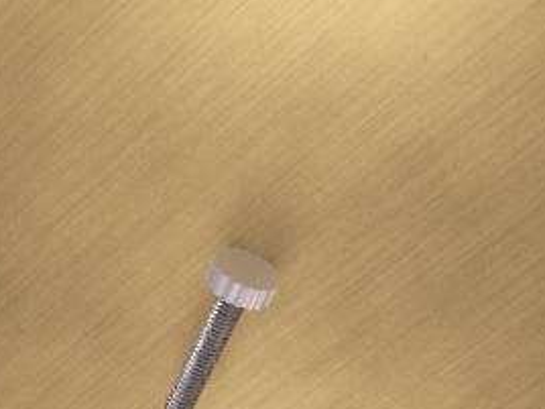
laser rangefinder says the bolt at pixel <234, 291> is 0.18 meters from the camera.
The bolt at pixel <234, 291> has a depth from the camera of 0.18 meters.
